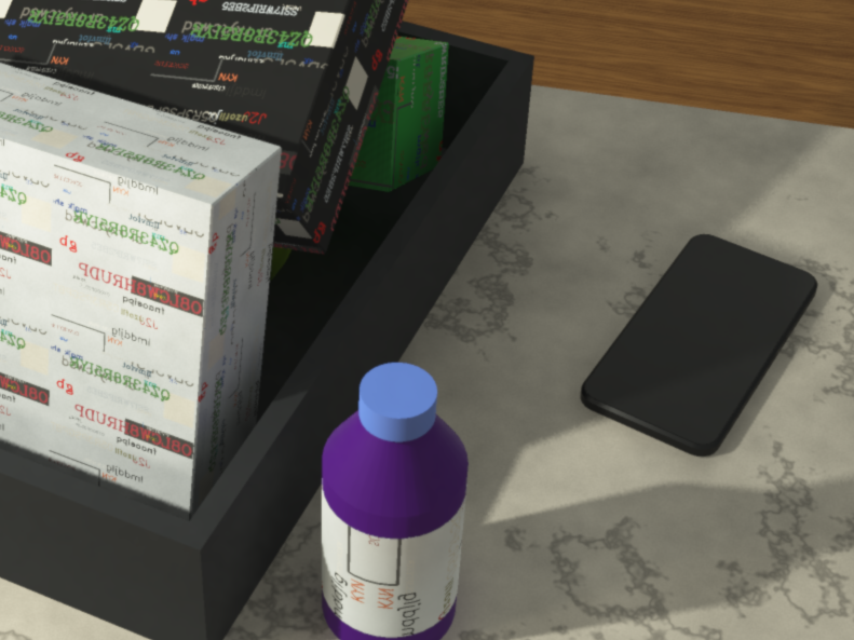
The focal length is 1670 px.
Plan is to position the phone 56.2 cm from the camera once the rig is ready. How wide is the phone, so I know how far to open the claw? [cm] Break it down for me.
Depth ~ 84.7 cm
Edge pixels: (641, 304), (762, 380)
Size in the image = sqrt((762 - 641)**2 + (380 - 304)**2) = 143 px
Actual size = depth * size in the image / focal length = 84.7 * 143 / 1670 = 7.3 cm
